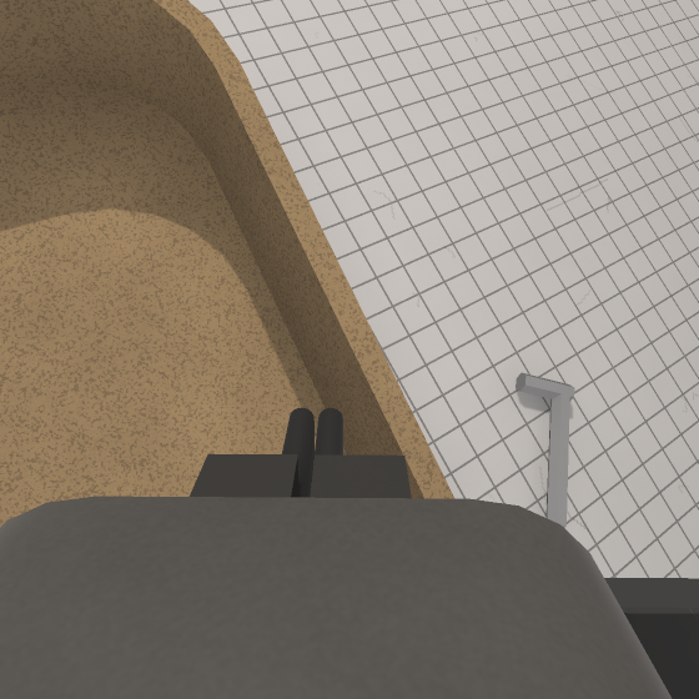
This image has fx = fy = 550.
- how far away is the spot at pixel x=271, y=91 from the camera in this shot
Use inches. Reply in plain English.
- Approximately 8 in.
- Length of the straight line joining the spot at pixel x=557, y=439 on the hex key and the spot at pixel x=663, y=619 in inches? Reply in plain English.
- Estimated: 4.9 in.
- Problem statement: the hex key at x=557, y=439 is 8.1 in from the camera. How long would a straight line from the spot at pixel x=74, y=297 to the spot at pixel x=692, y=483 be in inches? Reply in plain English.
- Straight line: 9.7 in.
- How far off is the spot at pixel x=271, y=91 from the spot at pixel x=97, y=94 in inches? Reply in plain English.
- 2.5 in
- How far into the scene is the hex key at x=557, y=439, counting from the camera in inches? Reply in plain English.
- The depth is 8.1 in.
